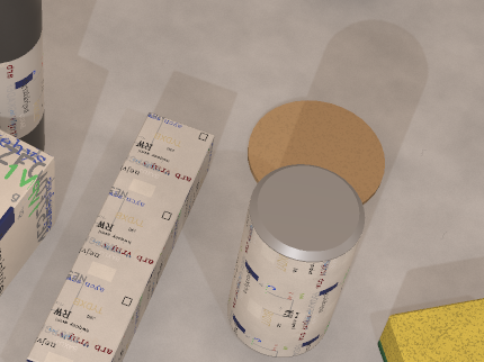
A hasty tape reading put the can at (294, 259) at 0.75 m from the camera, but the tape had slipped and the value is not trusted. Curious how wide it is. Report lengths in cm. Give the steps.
Depth: about 73.9 cm
Edge pixels: (241, 243), (344, 278)
Apparent size = sqrt((344 - 241)^2 + (278 - 243)^2) = 109 px
Focal length: about 1290 px
Real size = depth * apparent size / focal length = 73.9 * 109 / 1290 = 6.2 cm
